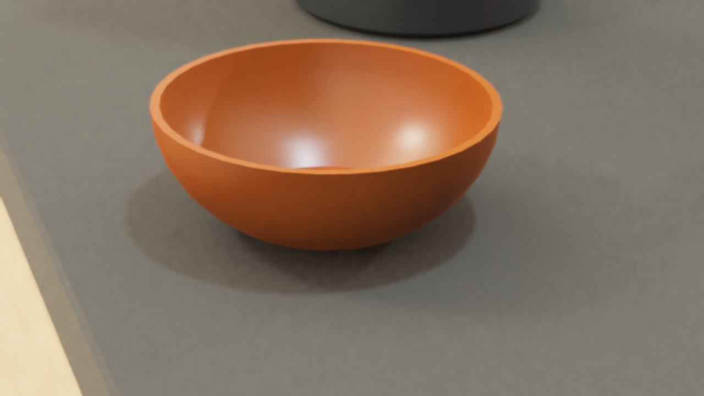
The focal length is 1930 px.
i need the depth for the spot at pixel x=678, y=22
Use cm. 82.5
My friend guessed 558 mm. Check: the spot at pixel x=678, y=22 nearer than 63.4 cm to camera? No.
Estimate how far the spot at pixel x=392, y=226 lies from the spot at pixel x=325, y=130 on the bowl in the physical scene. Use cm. 8.9
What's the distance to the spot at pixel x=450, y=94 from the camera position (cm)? 66.4
